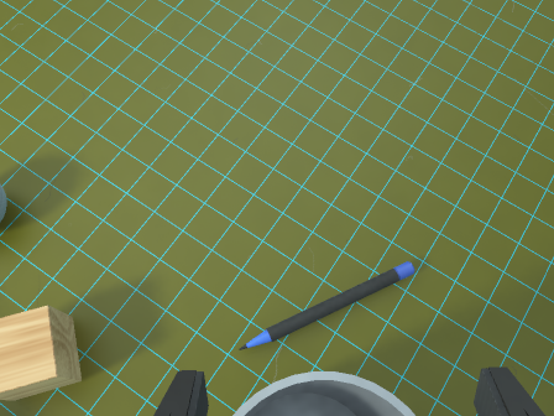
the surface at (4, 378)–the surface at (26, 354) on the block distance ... 1.4 centimeters
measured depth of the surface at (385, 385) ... 28.5 centimeters
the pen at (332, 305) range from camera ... 29.3 centimeters
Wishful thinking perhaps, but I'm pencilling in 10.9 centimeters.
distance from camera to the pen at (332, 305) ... 29.3 centimeters
